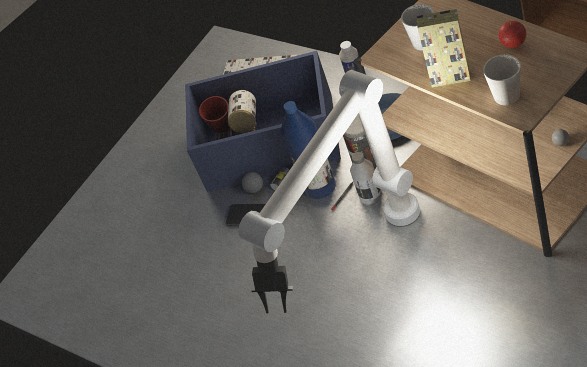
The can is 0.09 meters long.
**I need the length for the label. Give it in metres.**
0.09 meters.

